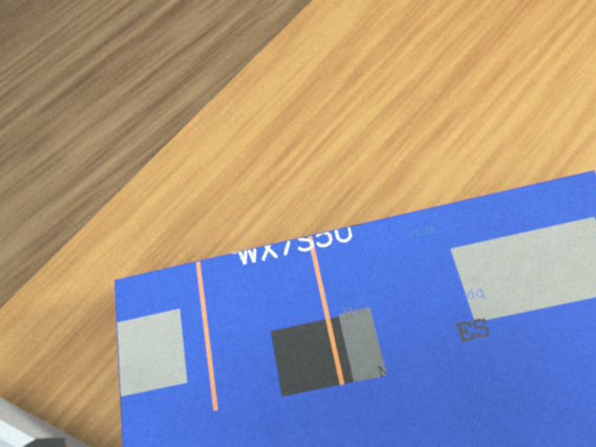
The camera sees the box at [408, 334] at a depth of 176 millimetres.
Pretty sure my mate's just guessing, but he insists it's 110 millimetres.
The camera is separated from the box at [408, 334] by 176 millimetres.
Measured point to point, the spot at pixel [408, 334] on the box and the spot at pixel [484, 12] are 184 millimetres apart.
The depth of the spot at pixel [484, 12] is 259 millimetres.
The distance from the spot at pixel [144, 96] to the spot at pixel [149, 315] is 138 millimetres.
